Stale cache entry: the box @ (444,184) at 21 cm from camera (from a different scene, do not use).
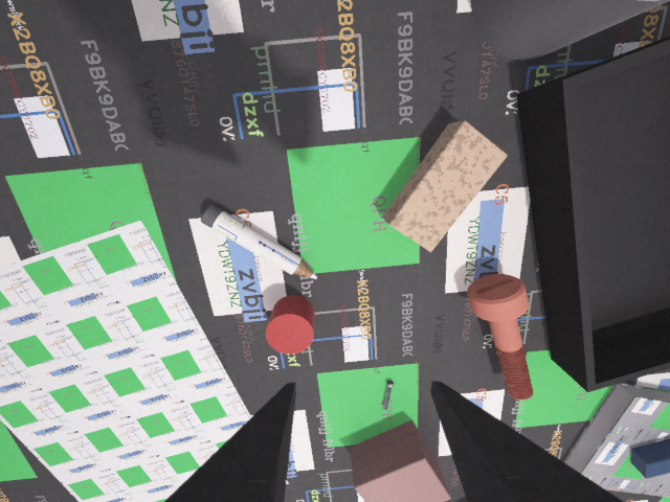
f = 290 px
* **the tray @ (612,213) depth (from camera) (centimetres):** 22
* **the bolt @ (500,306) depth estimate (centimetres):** 20
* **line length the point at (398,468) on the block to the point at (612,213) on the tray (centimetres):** 27
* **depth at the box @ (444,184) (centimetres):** 18
